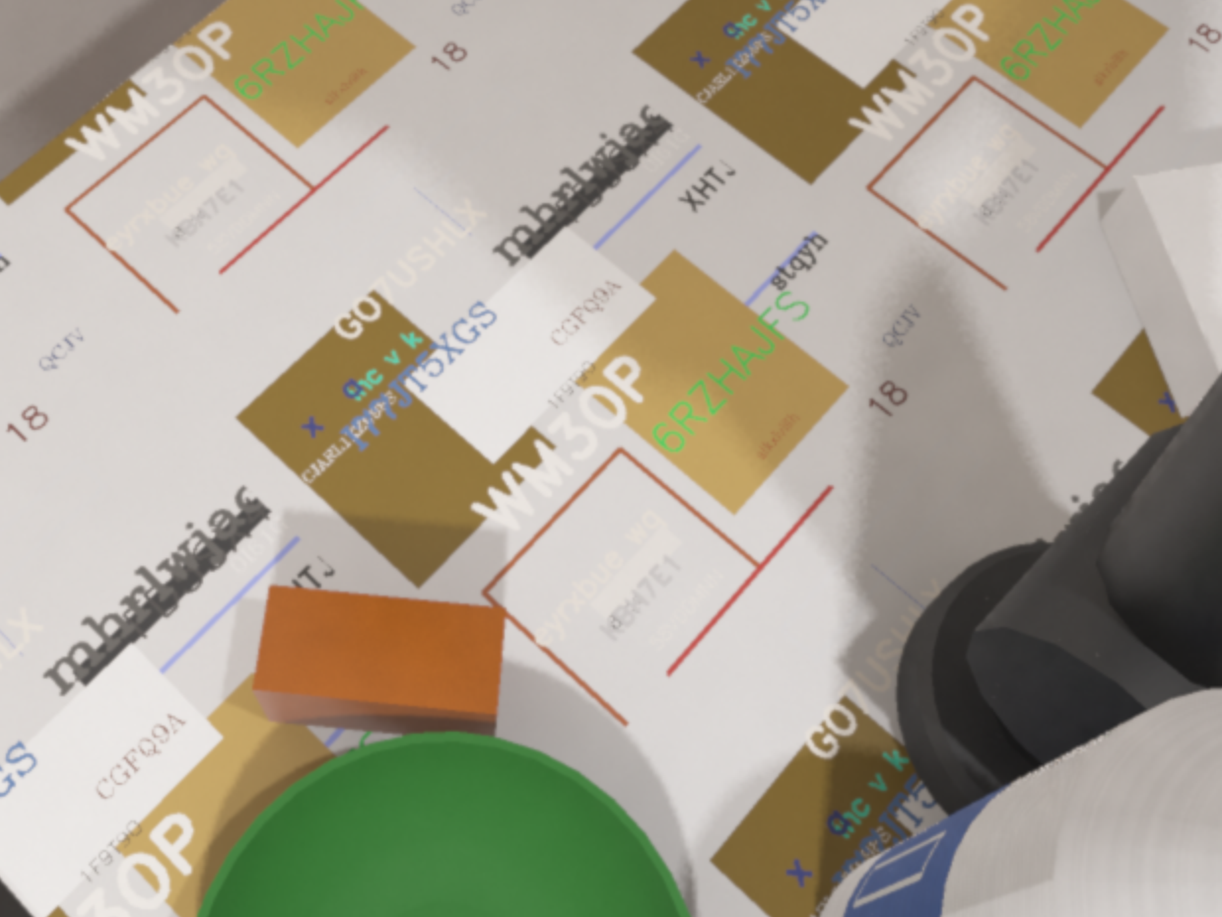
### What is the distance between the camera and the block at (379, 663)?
49 cm

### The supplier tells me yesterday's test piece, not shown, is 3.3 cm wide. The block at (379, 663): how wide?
4.6 cm

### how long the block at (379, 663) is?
7.7 cm

